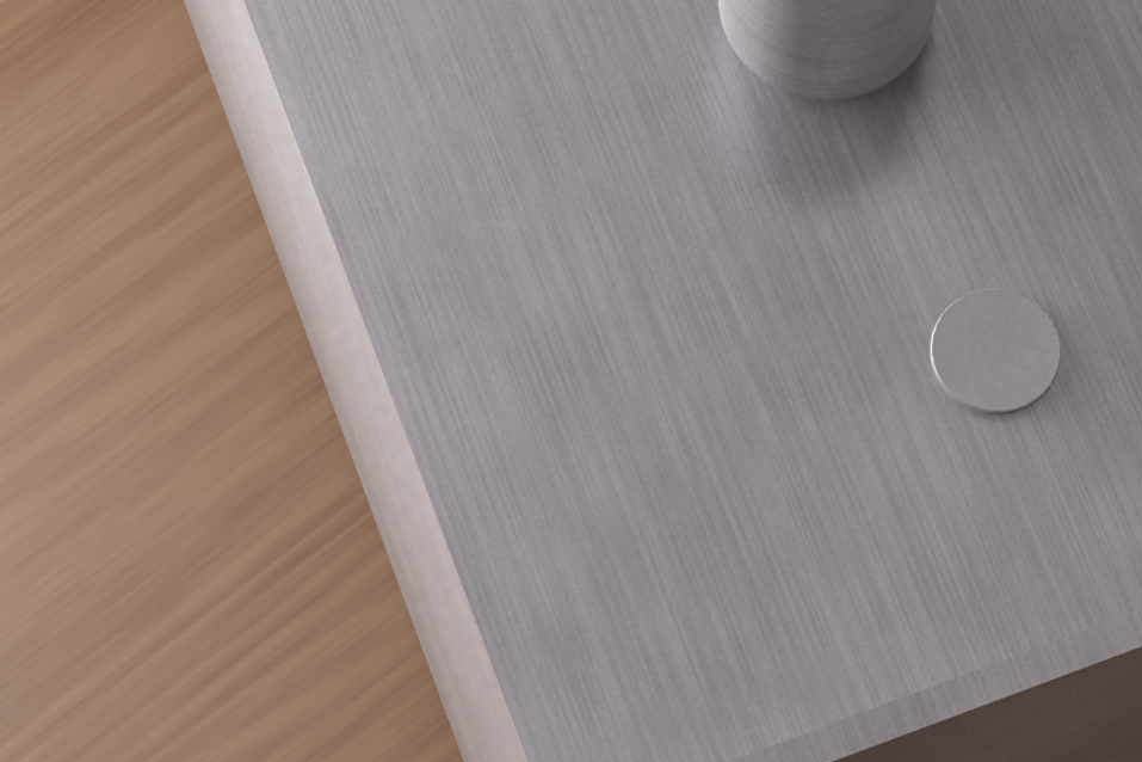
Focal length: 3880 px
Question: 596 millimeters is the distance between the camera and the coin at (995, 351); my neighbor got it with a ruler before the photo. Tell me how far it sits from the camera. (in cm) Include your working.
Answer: Depth ~ 59.6 cm (your figure)
Answer: 59.6 cm
